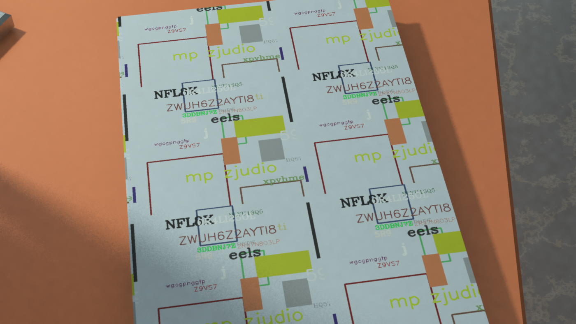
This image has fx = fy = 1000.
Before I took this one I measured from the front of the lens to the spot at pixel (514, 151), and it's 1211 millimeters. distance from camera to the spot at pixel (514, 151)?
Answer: 1211 millimeters
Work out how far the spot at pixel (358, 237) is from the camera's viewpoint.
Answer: Approximately 403 millimeters
